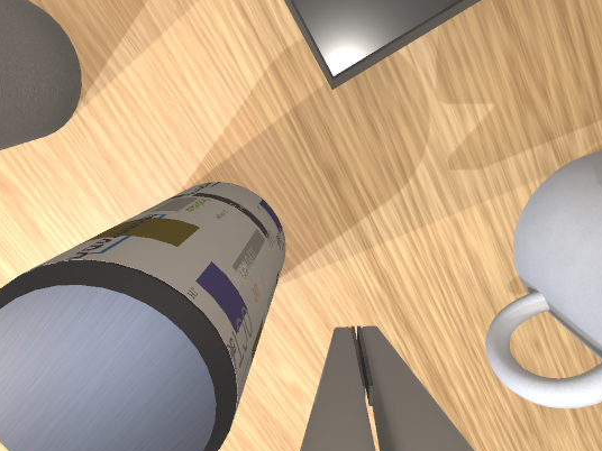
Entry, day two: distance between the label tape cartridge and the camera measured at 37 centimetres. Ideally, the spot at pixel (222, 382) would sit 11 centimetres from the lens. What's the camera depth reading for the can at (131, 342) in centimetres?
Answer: 9 centimetres
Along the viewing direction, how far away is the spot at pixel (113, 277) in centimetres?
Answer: 9 centimetres
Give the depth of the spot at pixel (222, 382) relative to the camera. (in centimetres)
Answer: 10 centimetres
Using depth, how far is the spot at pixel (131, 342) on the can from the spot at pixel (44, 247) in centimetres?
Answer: 16 centimetres
